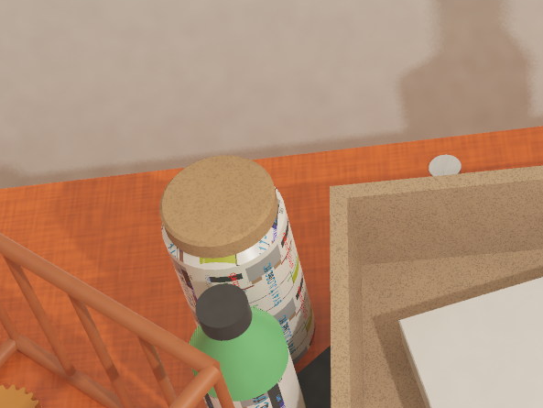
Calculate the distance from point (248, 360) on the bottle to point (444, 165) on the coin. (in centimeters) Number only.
27
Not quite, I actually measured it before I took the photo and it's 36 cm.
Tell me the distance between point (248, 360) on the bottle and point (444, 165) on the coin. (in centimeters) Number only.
36
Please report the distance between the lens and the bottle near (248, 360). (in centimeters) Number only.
103.7
